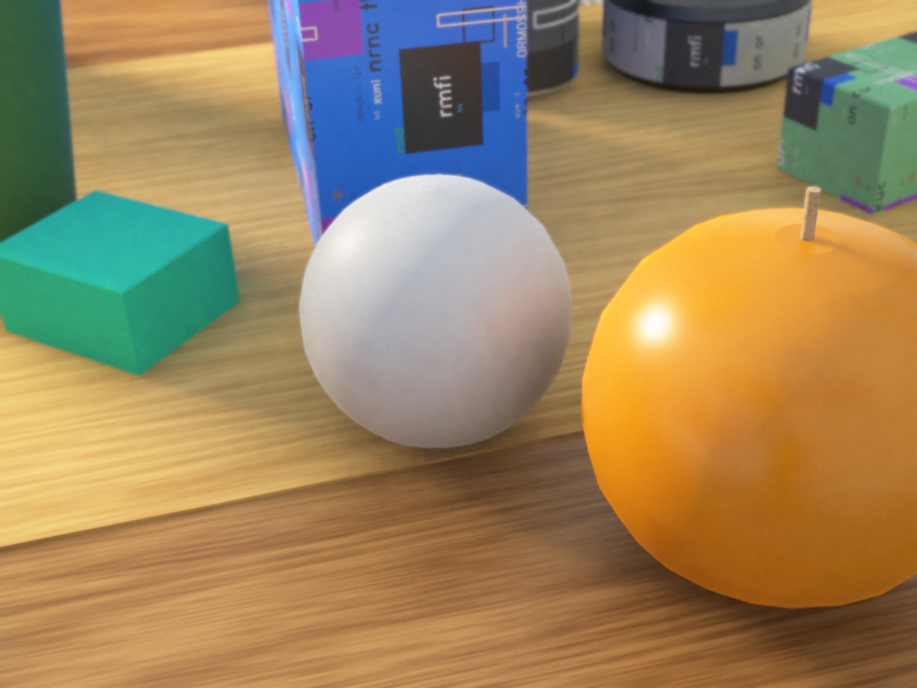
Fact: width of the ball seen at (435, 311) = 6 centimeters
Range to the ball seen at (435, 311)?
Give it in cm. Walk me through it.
Real size = 6.0 cm (given)
Endpoints: (299, 311), (571, 311)
Size in the image = 571 - 299 = 272 px
Focal length: about 1250 px
Depth = focal length * real size / size in the image = 1250 * 6.0 / 272 = 27.6 cm
